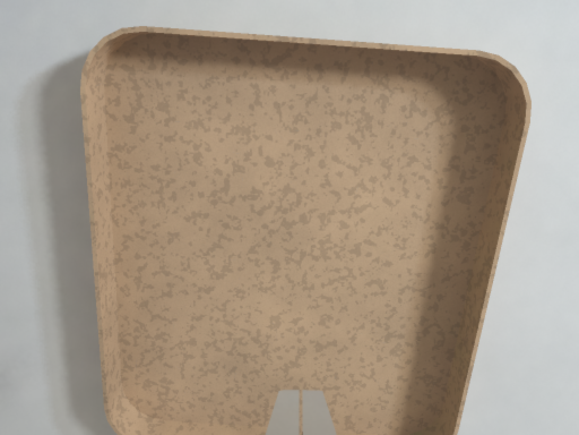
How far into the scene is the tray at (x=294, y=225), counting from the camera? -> It's about 25cm away.
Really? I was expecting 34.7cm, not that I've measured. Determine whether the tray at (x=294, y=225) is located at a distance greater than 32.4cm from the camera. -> No
